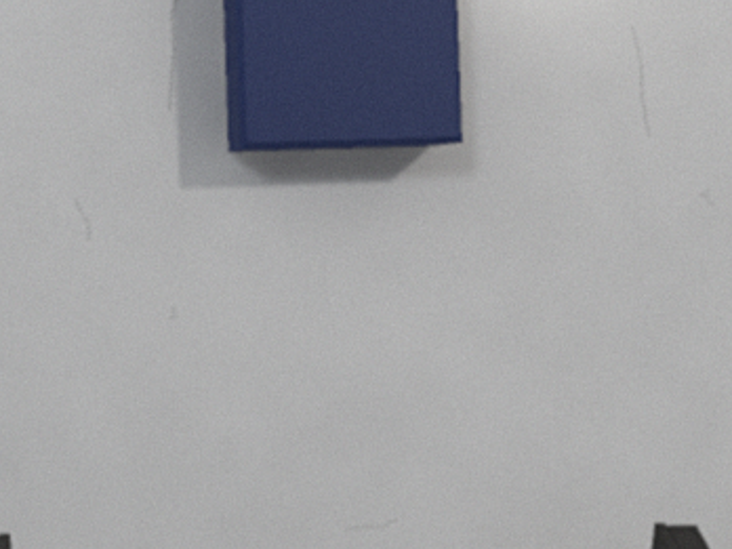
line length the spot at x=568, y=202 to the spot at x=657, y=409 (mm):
45
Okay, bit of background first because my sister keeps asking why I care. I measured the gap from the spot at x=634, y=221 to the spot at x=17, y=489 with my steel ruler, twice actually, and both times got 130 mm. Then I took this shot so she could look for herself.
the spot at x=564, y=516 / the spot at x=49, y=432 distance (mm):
102
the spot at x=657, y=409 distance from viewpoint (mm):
250
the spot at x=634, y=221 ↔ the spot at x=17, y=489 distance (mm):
130
